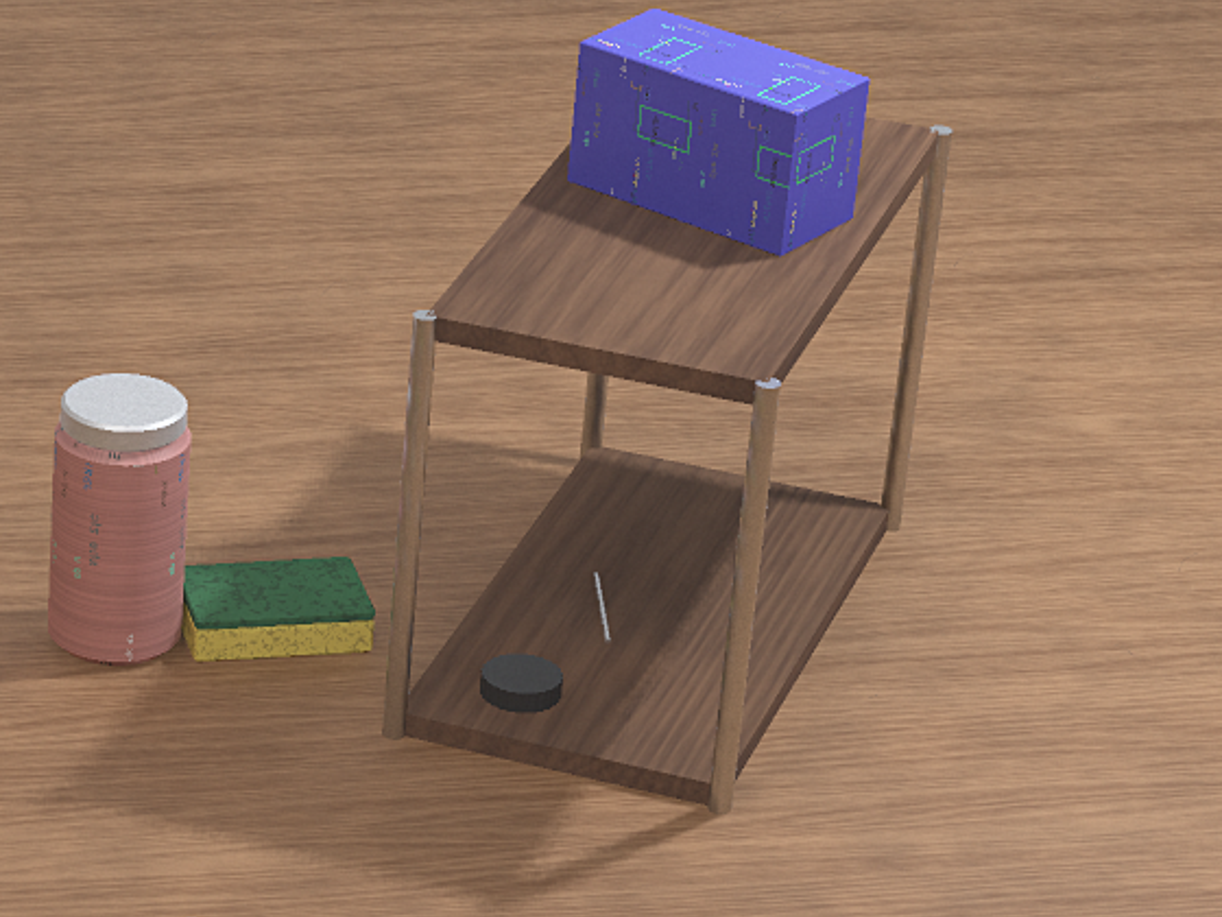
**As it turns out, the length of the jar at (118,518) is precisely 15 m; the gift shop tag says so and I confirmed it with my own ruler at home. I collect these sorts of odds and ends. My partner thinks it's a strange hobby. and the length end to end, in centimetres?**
It looks closer to 15 cm, so I'd double-check that 15 m.

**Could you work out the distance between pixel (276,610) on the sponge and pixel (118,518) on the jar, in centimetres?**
It's about 11 cm.

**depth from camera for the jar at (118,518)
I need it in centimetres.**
The camera is 263 cm from the jar at (118,518).

